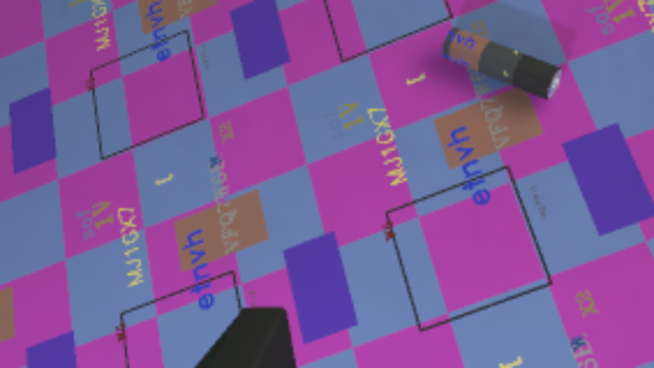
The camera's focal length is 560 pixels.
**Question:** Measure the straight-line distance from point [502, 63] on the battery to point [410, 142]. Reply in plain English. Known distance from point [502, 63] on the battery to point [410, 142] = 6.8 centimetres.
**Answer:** It comes to 6.8 centimetres.

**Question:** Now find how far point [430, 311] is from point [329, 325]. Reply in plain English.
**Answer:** 5.6 centimetres

